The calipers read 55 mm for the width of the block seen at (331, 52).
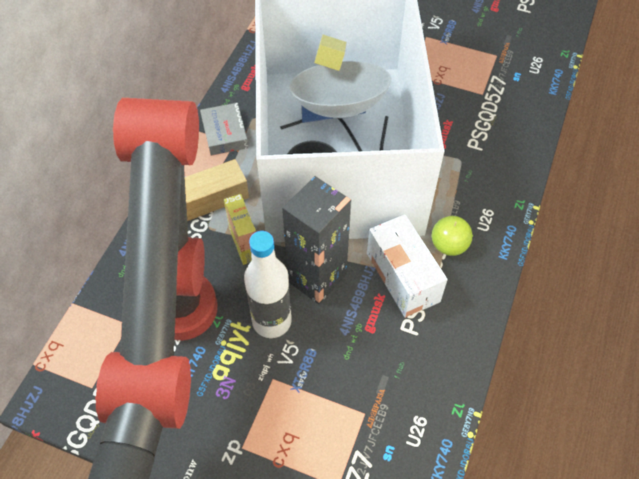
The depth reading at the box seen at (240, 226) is 1445 mm.
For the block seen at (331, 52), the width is 55 mm.
